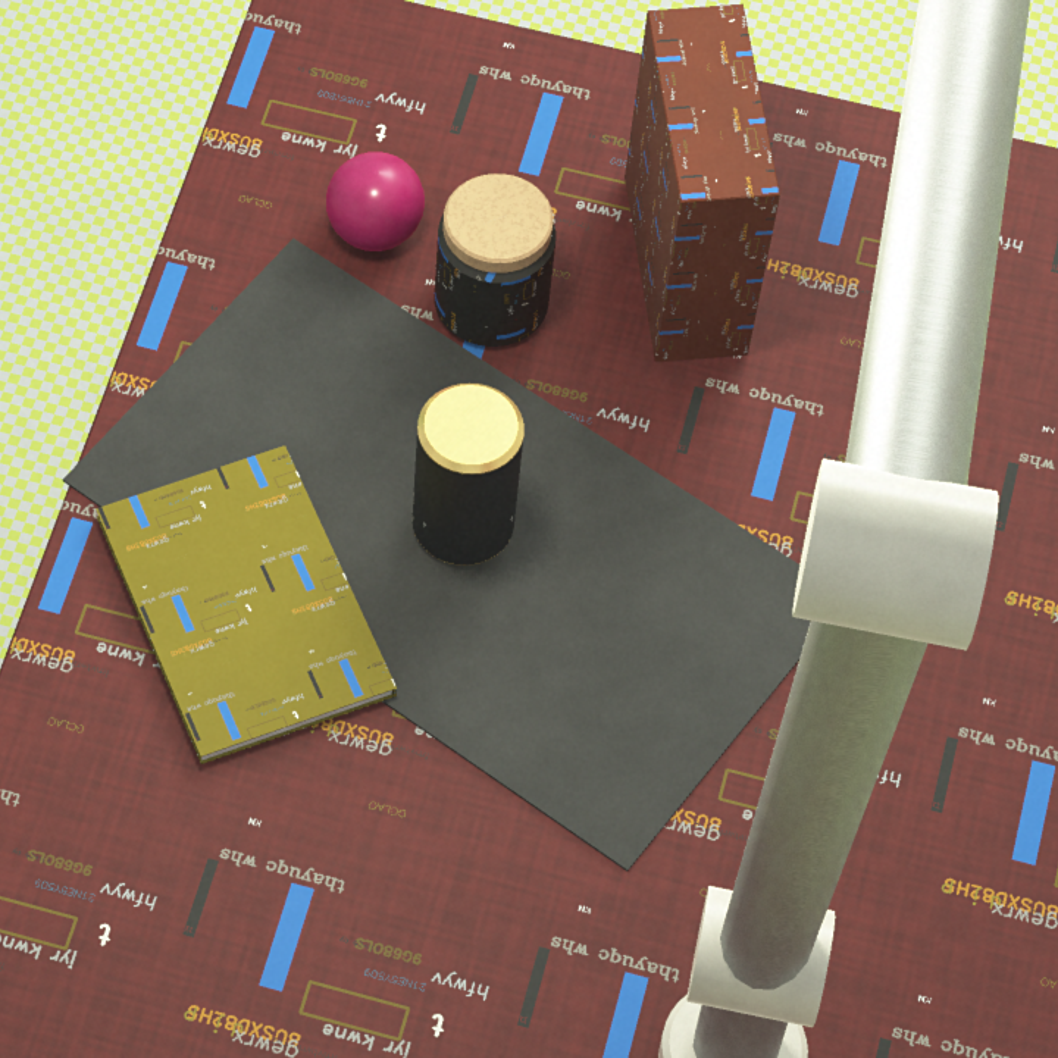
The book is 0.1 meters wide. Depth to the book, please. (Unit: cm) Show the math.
Physical span ≈ 10.0 cm (your figure)
Endpoints: (149, 643), (339, 562)
Apparent span = √((339 − 149)² + (643 − 562)²) = 207 px
Focal length ≈ 3560 px
Depth = focal length × physical span ÷ apparent span = 3560 × 10.0 ÷ 207 = 172.0 cm
